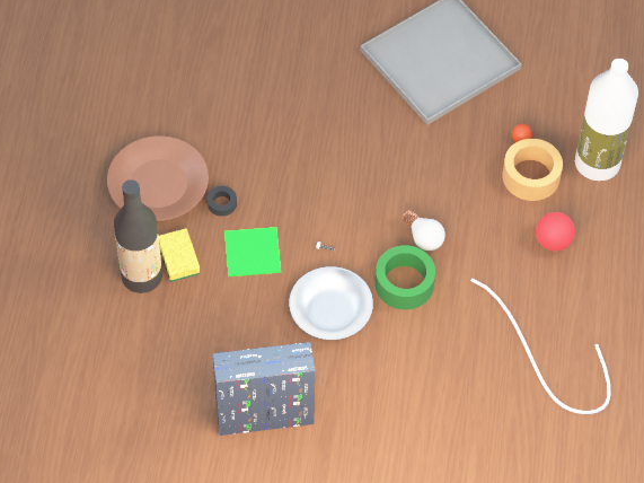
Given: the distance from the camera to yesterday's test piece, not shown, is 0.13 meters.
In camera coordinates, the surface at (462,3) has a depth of 4.1 meters.
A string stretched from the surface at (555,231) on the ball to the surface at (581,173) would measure 0.2 meters.
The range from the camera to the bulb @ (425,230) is 3.7 meters.
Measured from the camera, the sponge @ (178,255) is 3.7 meters away.
